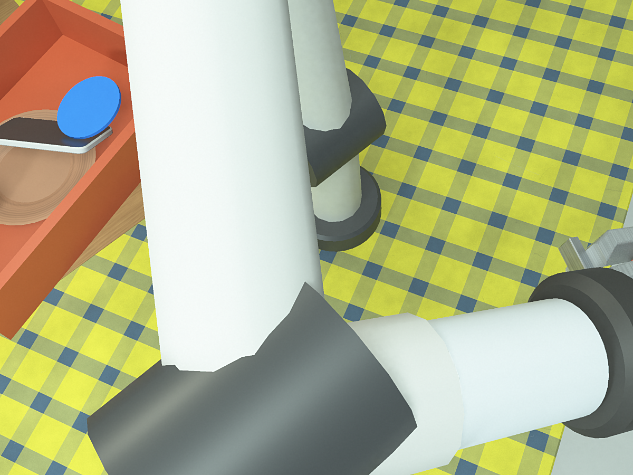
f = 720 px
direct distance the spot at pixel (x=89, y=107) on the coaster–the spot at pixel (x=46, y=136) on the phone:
6.2 centimeters
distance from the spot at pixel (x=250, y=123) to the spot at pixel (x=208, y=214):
3.3 centimeters
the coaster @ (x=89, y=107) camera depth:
85.7 centimeters
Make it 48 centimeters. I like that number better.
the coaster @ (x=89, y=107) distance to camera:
85.7 centimeters
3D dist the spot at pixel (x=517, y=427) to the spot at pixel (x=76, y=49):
87.6 centimeters
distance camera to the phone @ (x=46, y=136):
85.8 centimeters
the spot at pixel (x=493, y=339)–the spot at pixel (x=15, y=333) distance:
67.1 centimeters
